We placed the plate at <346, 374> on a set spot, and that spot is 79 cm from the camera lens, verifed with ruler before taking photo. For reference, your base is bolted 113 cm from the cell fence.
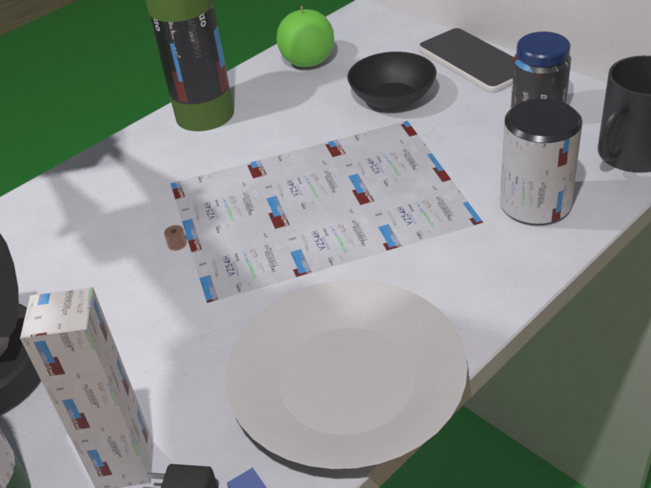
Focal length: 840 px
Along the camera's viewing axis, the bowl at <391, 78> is 117 cm out.
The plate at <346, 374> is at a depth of 79 cm.
